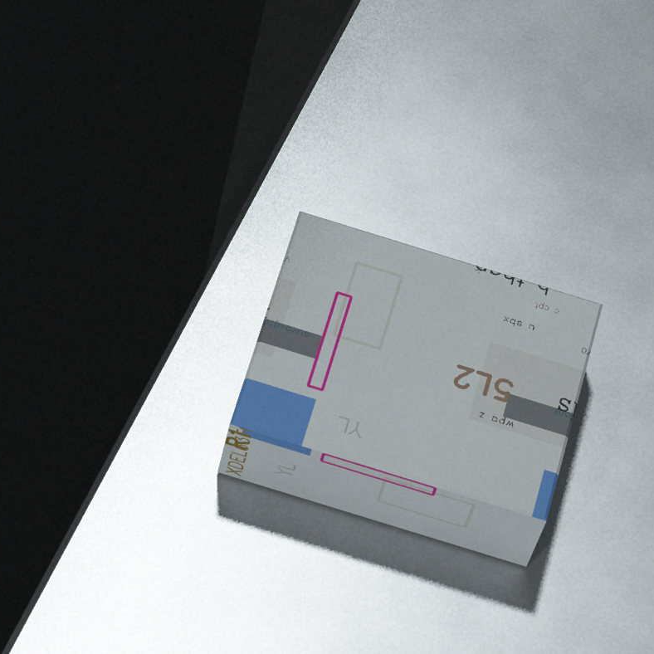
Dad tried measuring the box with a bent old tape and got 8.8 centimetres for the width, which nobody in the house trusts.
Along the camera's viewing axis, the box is 83.7 centimetres out.
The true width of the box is 8.2 centimetres.
